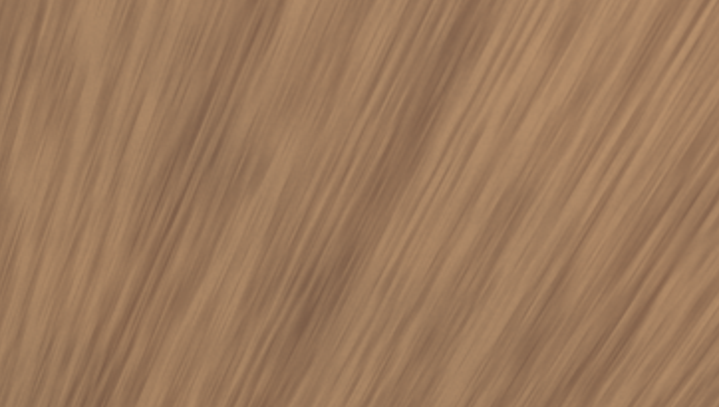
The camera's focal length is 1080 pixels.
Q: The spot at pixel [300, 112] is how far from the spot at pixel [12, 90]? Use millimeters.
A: 56 millimetres
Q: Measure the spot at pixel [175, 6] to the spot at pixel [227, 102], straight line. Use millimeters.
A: 19 millimetres
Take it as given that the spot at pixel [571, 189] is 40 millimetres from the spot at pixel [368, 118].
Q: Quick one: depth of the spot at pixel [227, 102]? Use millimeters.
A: 206 millimetres
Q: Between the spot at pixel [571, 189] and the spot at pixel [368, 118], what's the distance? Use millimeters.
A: 40 millimetres
